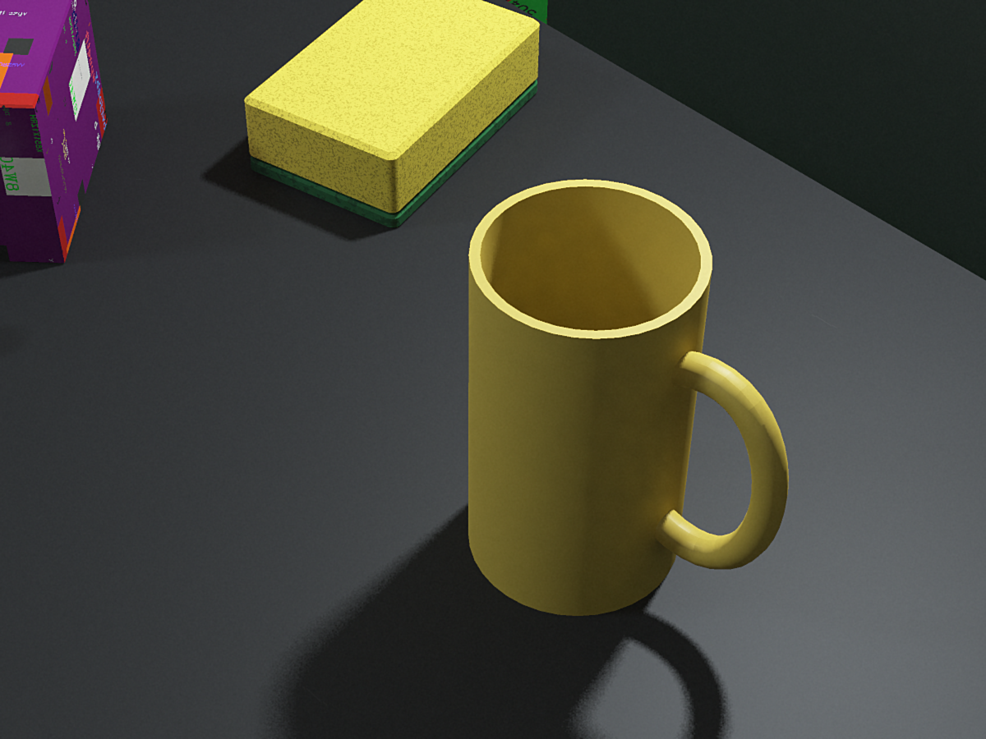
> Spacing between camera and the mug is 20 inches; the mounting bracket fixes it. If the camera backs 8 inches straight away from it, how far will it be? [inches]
Going by the figure you gave, it's 28 inches.
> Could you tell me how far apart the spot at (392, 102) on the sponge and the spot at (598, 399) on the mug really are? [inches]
The segment joining the spot at (392, 102) on the sponge and the spot at (598, 399) on the mug has a length of 9.1 inches.
